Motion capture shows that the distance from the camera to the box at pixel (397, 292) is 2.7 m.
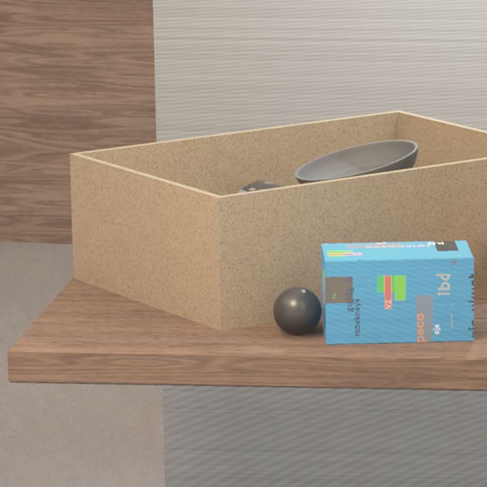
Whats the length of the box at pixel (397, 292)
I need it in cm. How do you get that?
Distance ≈ 270.0 cm (given)
Endpoints: (321, 294), (473, 291)
Size in the image = √((473 − 321)² + (294 − 291)²) = 152 px
Focal length ≈ 3130 px
Actual size = distance × size in the image ÷ focal length = 270.0 × 152 ÷ 3130 = 13.1 cm
